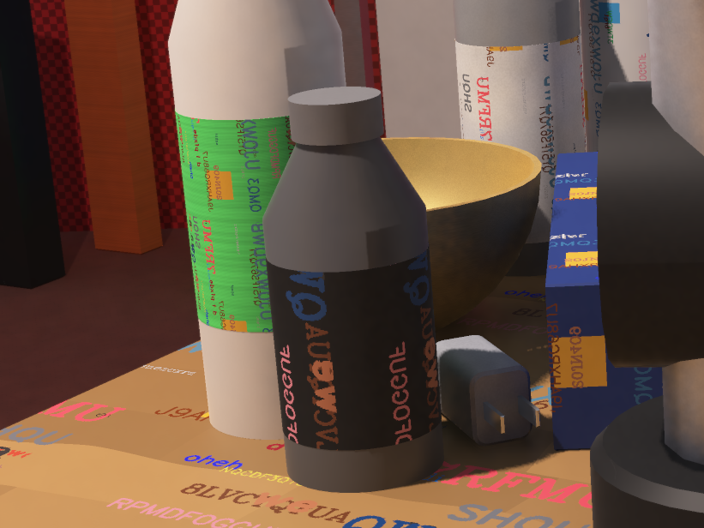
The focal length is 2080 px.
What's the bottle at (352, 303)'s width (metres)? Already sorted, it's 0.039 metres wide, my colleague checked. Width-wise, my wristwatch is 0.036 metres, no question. 0.039 metres
